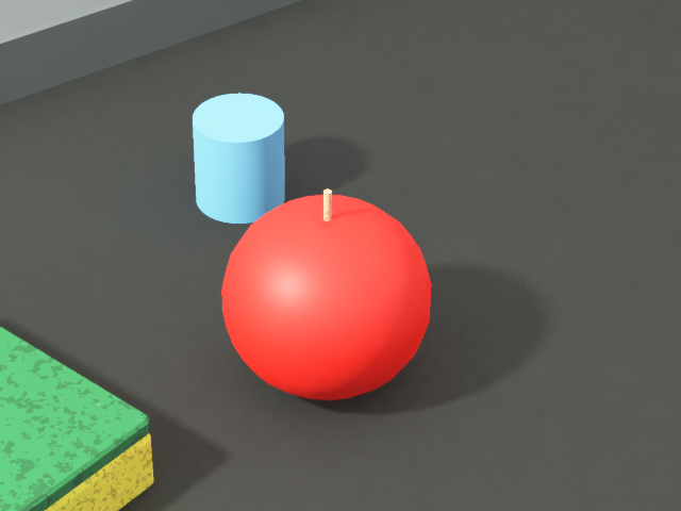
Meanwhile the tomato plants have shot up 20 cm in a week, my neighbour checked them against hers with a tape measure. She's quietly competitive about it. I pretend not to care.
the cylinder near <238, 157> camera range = 63 cm
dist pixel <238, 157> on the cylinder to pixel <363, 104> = 10 cm
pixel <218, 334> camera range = 60 cm
